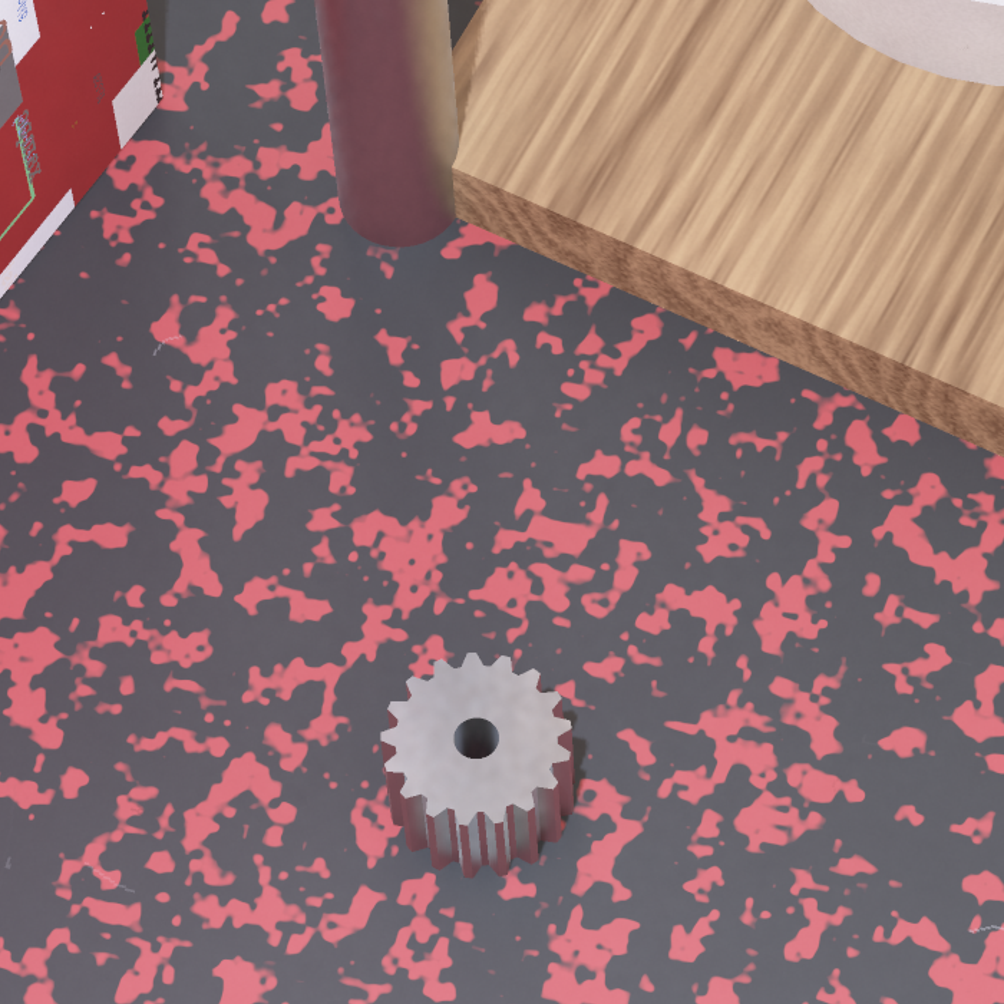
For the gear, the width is 0.029 m.
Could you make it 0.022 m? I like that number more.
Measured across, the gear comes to 0.029 m.
